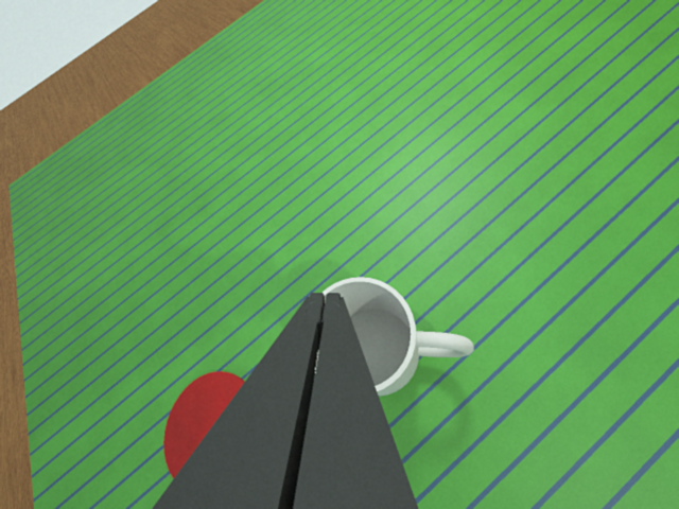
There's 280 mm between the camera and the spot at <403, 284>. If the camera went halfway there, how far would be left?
140 mm
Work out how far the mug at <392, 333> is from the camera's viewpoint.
approx. 260 mm
